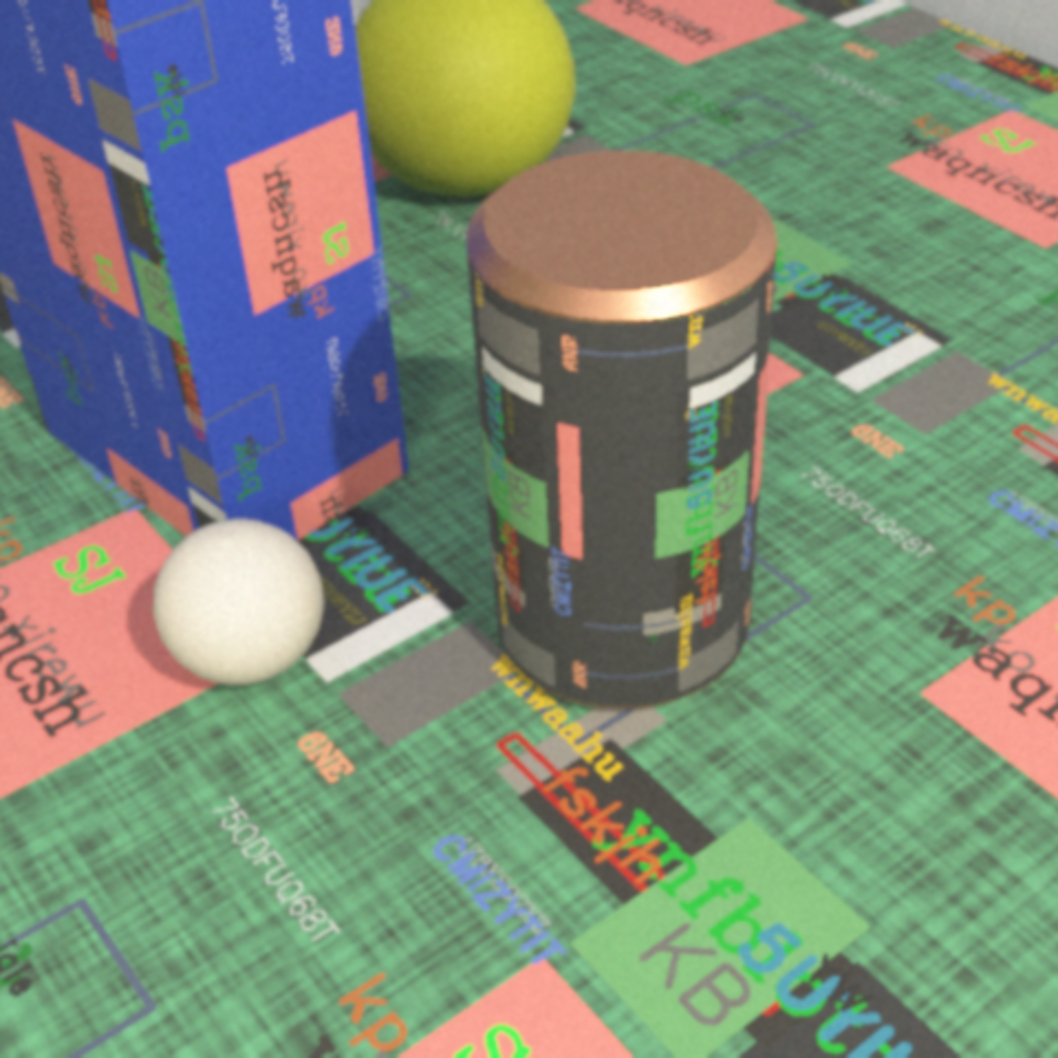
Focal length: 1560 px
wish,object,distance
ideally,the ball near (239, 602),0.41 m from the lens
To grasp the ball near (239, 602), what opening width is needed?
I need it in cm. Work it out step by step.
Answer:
Distance from the camera ~ 37.7 cm
Edge pixels: (179, 661), (297, 543)
Size in pixels = sqrt((297 - 179)**2 + (661 - 543)**2) = 167 px
True size = distance from the camera * size in pixels / focal length = 37.7 * 167 / 1560 = 4.0 cm
